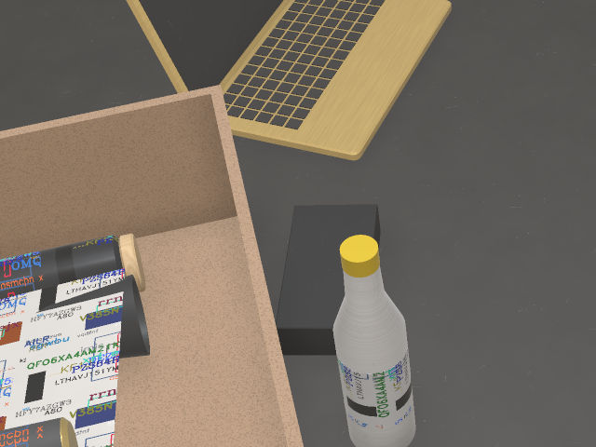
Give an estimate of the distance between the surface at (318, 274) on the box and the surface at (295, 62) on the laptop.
38.2 cm

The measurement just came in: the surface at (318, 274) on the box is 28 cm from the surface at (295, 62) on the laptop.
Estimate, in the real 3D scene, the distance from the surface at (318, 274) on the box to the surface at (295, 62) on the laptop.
28 cm

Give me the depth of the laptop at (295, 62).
113 cm

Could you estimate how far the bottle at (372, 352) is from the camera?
76 cm

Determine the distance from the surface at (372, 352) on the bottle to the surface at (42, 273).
28.4 cm

